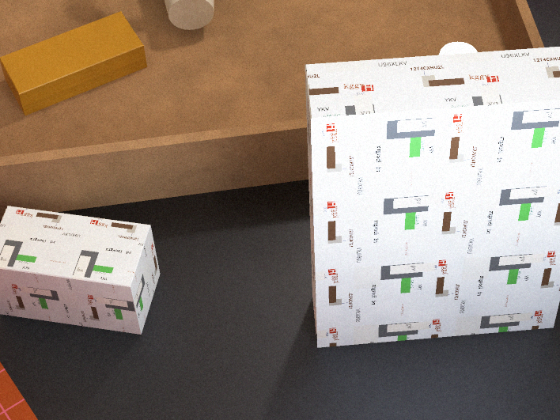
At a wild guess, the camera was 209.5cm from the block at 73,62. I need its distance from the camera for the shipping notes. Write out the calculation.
Real span ≈ 6.4 cm
Edges: (63, 33), (85, 91)
Span in the image = √((85 − 63)² + (91 − 33)²) = 62 px
Focal length ≈ 1230 px
Depth = focal length × real span / span in the image = 1230 × 6.4 / 62 = 127.0 cm
